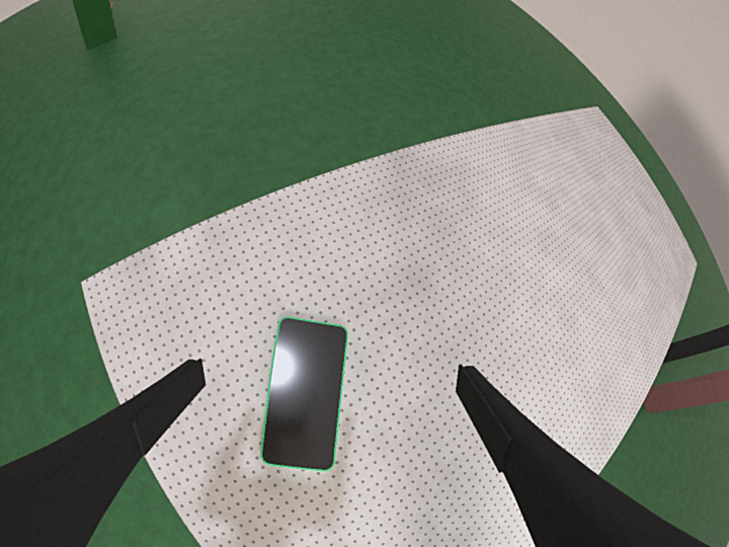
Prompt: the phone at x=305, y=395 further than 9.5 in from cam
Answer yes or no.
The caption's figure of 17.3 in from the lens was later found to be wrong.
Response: Yes.

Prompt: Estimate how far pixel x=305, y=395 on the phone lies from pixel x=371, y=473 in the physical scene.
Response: 4.1 in.

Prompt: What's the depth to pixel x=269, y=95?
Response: 57.2 in.

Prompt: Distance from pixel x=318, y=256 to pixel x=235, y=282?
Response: 3.7 in.

